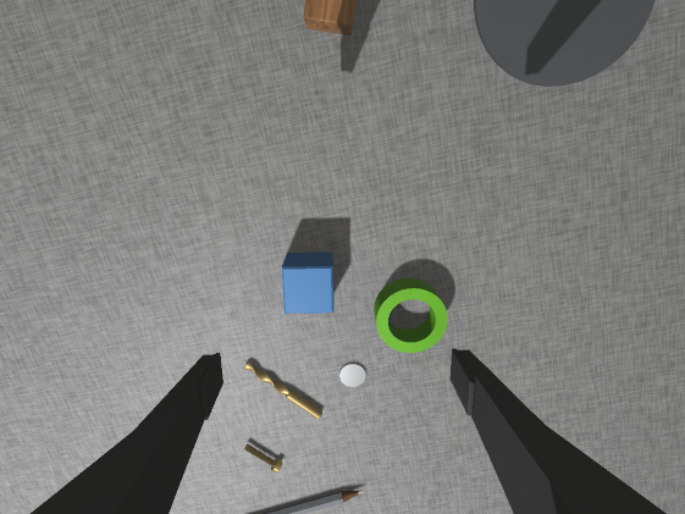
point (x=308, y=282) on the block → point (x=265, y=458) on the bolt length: 16.6 cm
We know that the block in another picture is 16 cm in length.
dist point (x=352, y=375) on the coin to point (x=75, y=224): 22.3 cm
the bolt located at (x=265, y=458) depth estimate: 32.9 cm
